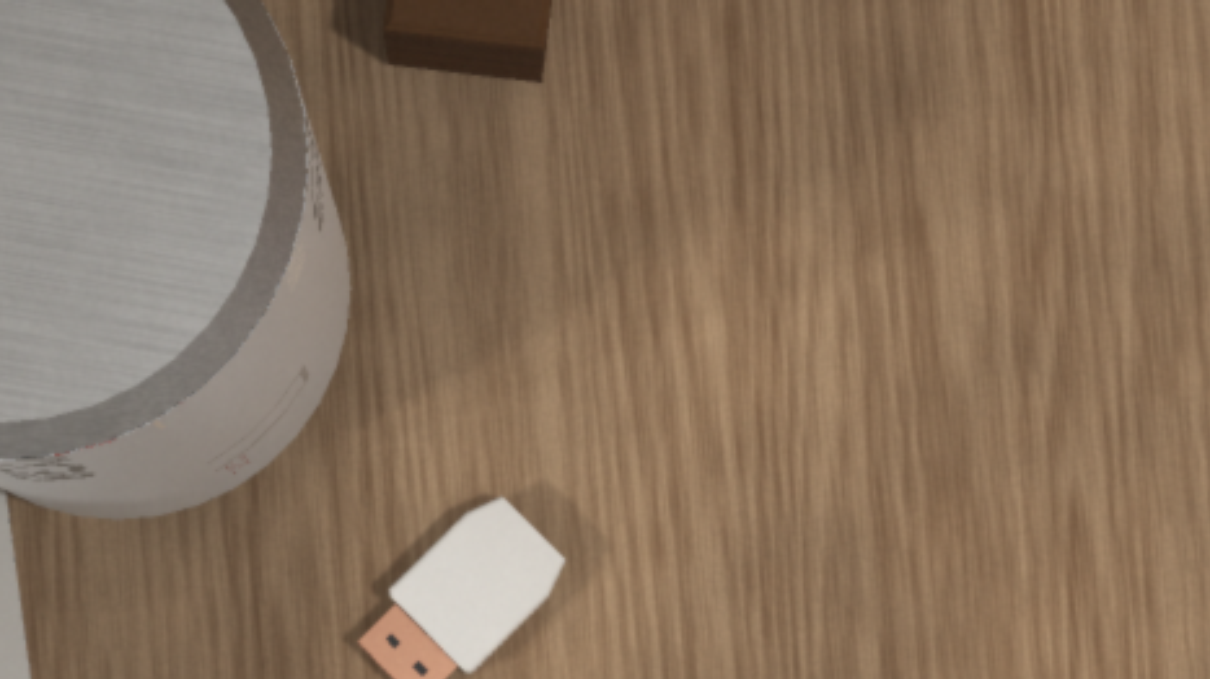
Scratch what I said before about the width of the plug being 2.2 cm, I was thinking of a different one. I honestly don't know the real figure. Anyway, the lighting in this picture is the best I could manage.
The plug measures 1.8 cm across.
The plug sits 43.3 cm from the camera.
